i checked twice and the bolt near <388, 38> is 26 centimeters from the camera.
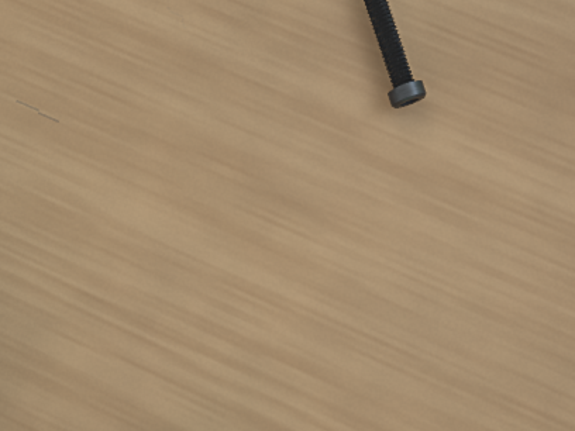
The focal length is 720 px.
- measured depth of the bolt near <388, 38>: 26 centimeters
